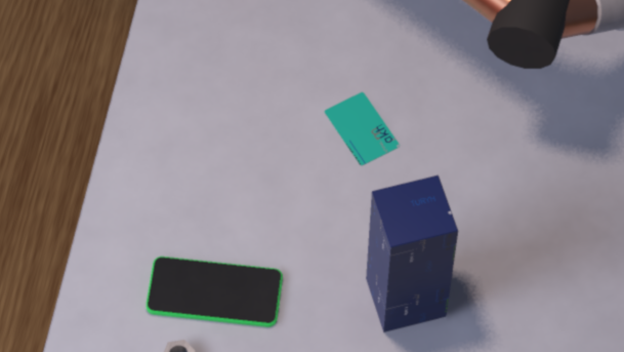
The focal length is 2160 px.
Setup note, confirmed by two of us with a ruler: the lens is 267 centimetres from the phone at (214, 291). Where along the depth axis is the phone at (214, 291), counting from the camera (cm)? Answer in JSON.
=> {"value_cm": 267}
